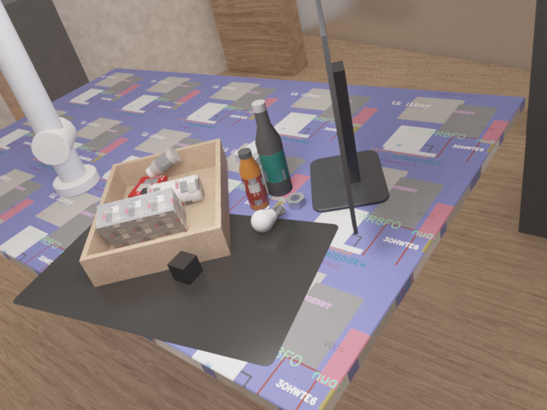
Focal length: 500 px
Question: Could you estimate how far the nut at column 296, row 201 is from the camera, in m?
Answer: 1.111m

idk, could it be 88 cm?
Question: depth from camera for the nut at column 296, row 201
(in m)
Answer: 1.111m

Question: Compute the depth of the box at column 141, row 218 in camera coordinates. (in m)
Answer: 1.064m

